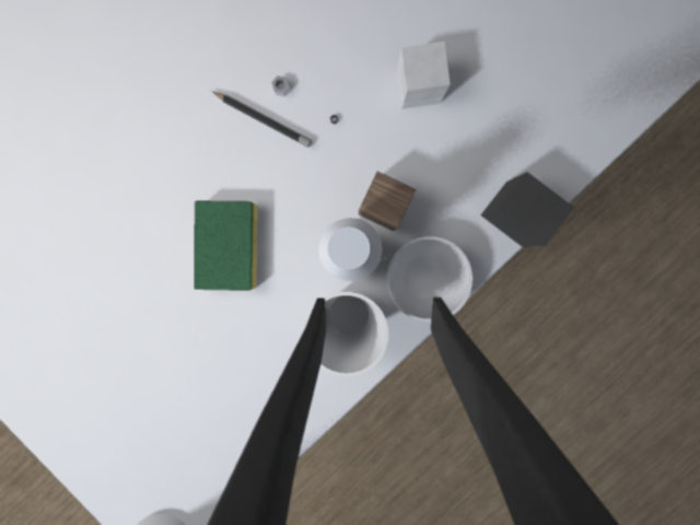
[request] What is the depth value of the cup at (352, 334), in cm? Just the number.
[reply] 41
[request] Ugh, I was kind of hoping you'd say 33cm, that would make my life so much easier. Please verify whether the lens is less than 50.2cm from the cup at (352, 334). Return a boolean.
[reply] True
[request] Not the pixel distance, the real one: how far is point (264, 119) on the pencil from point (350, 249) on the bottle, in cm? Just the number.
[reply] 25.2
